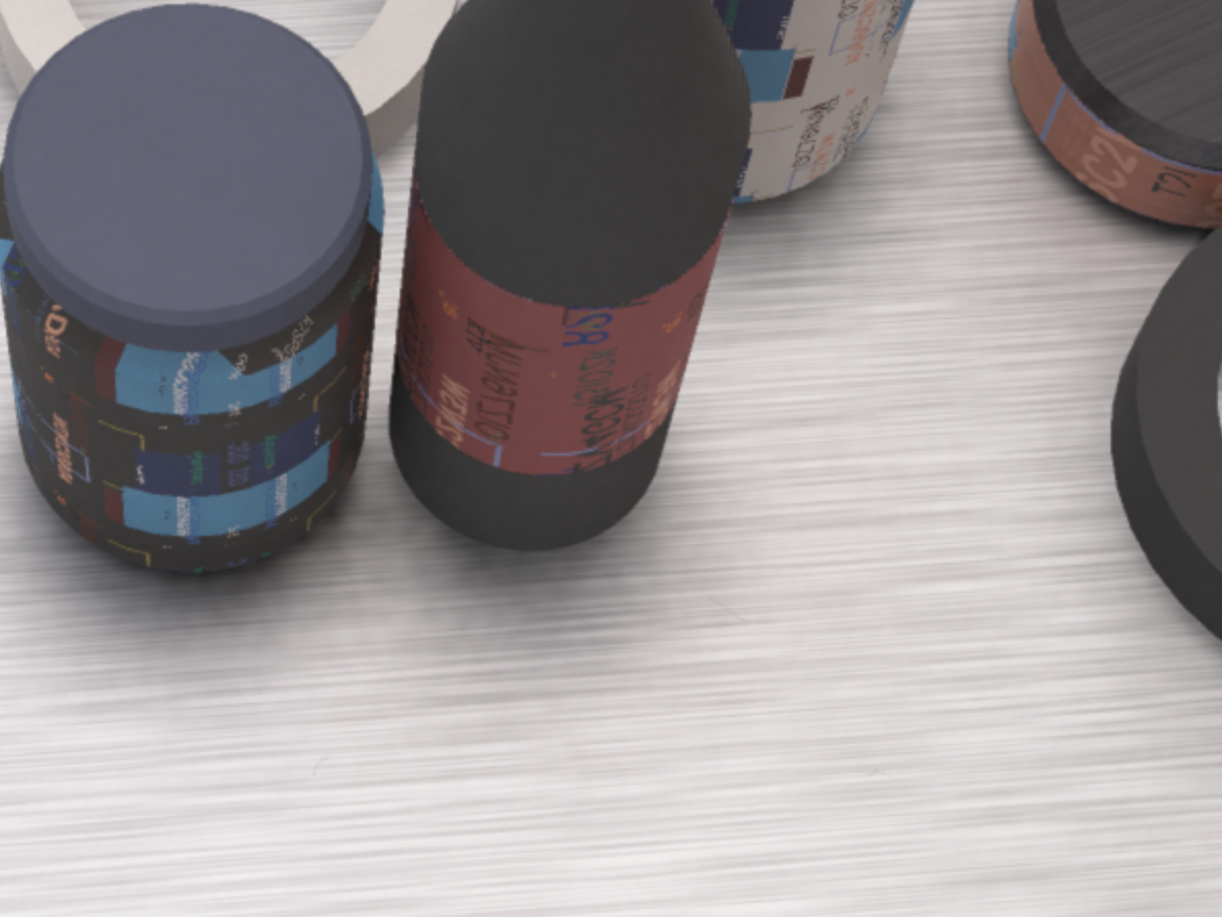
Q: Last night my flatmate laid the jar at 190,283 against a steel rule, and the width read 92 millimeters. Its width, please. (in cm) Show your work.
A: Real size ≈ 9.2 cm (given)
Answer: 9.2 cm
